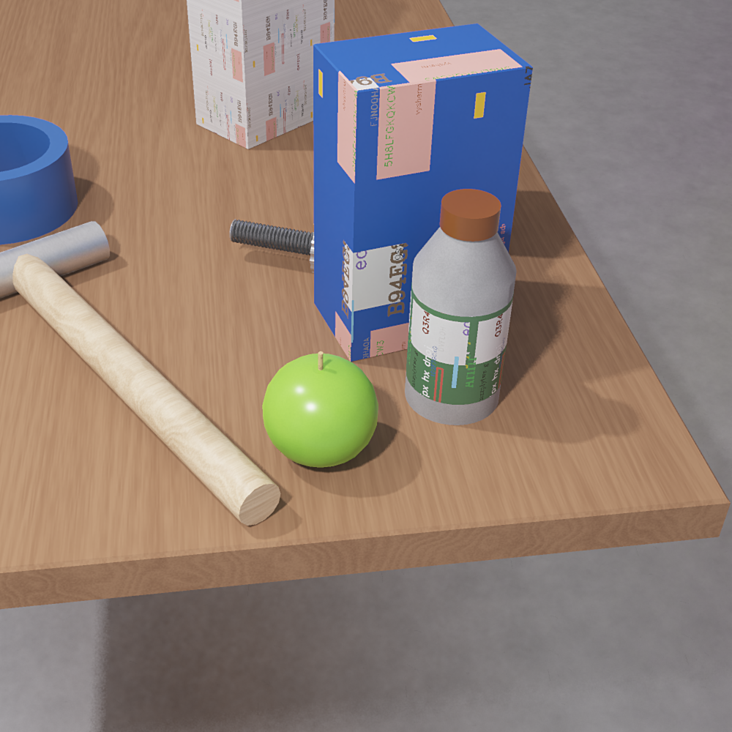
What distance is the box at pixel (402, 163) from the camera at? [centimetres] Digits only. 56
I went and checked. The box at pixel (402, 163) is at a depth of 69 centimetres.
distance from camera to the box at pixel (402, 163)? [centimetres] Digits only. 69
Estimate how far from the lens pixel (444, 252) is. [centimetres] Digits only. 66.1
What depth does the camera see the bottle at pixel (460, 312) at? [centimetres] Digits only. 66.8
